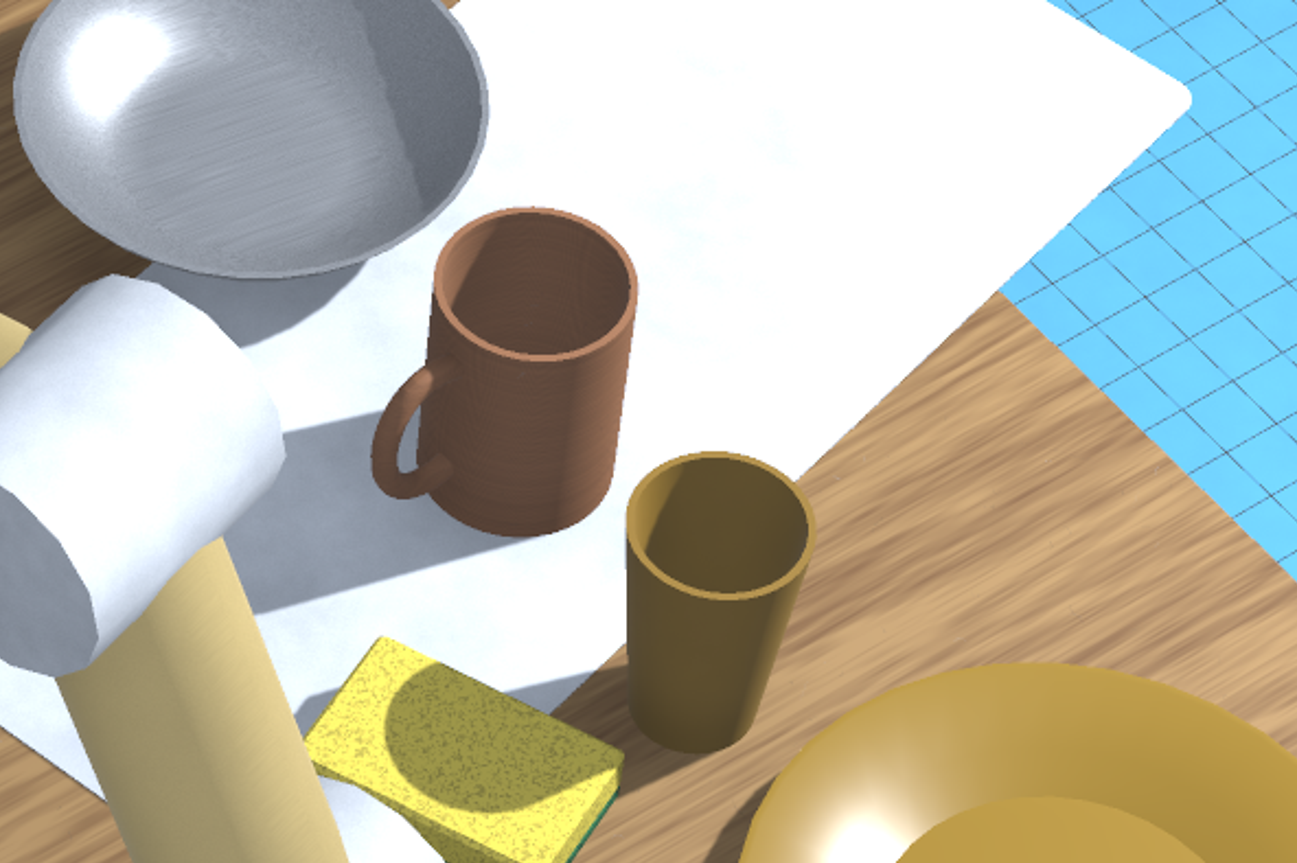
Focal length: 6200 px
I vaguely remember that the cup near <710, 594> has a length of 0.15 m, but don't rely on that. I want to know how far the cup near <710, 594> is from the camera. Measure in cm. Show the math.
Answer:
Actual size ≈ 11.2 cm
Opposite edges: (720, 452), (720, 748)
Size in pixels = 748 - 452 = 296 px
Depth = focal length × actual size / size in pixels = 6200 × 11.2 / 296 = 234.6 cm
